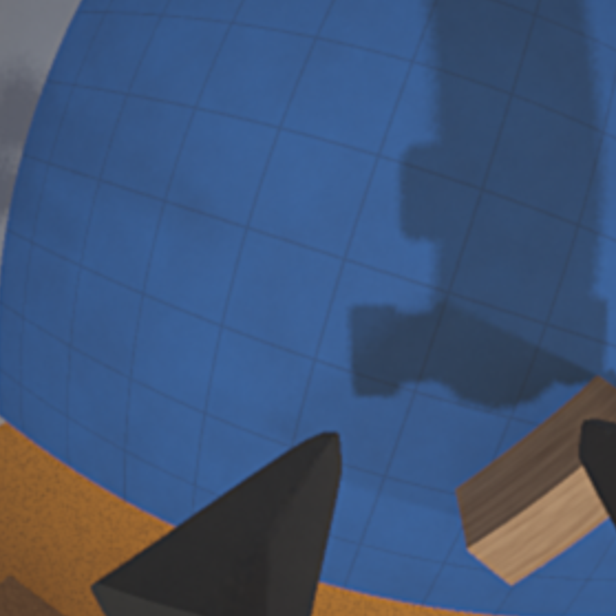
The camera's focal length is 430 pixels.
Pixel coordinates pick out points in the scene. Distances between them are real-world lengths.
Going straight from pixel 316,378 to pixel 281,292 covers 50mm.
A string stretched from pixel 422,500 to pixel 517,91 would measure 237mm.
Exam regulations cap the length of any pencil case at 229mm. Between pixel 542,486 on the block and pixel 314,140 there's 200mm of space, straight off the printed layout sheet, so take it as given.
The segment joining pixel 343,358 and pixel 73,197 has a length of 199mm.
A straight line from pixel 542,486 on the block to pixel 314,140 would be 200mm long.
